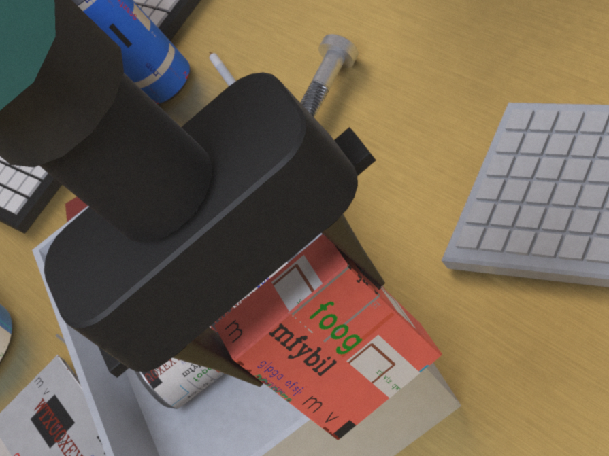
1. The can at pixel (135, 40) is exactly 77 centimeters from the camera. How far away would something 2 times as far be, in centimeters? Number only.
154
